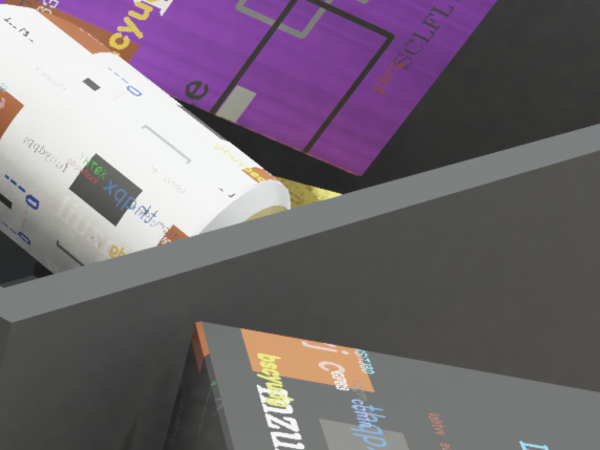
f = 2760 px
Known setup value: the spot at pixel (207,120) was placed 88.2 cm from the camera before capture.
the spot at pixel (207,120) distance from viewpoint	88.2 cm.
